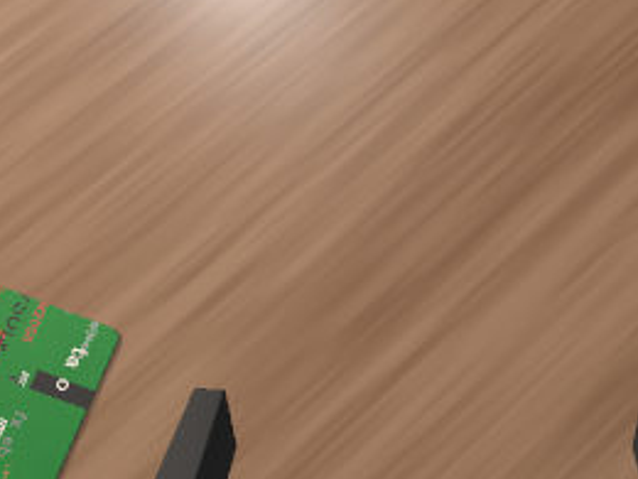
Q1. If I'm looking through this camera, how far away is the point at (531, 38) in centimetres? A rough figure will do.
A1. 25 cm

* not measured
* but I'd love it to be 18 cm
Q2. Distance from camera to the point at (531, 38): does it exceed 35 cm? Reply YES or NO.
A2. NO

